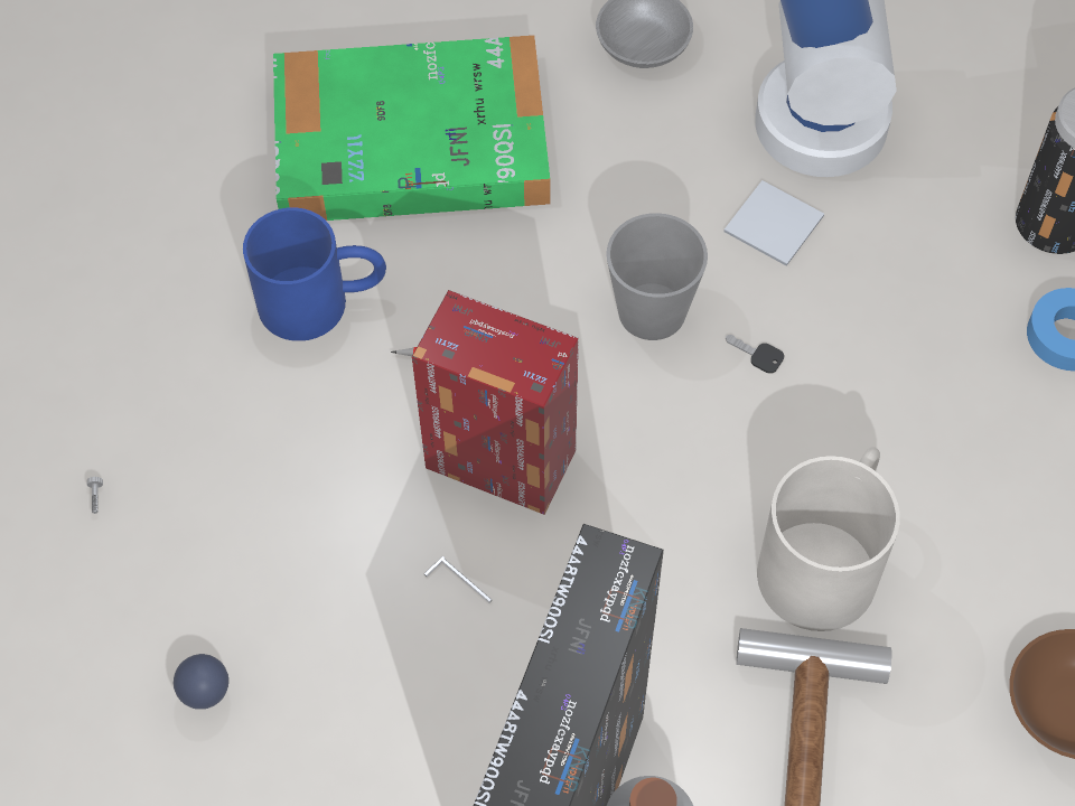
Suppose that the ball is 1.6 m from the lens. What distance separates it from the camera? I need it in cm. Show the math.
Distance from the camera: about 160.0 cm (your figure)
No estimate is needed, so the answer is 160.0 cm.
